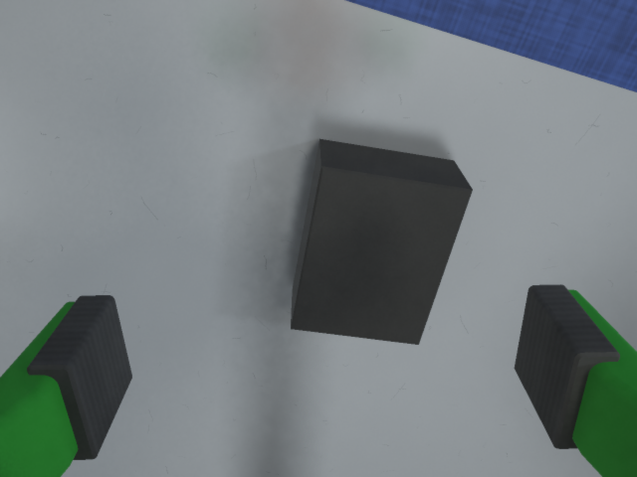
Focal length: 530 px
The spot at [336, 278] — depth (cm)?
21.2 cm.
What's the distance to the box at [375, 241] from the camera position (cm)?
20.4 cm.
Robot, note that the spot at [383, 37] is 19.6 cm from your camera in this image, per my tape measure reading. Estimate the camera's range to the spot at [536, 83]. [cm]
20.6 cm.
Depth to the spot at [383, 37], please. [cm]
19.6 cm.
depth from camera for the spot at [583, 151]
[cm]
22 cm.
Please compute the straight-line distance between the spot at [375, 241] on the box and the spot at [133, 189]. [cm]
10.4 cm.
